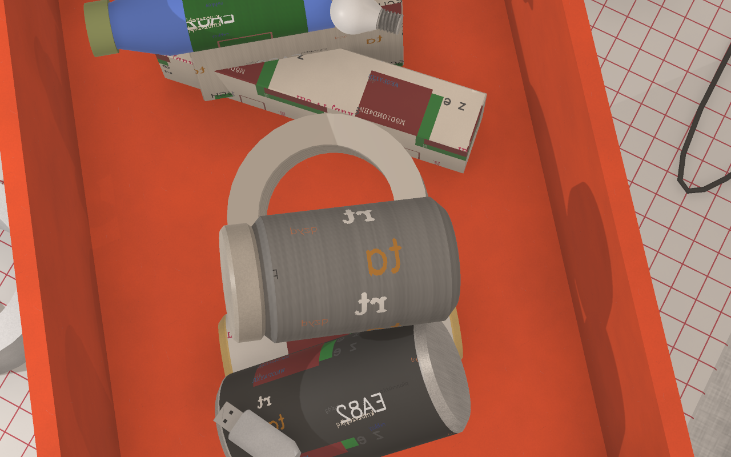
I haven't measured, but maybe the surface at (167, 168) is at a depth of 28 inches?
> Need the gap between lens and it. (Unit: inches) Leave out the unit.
34.2
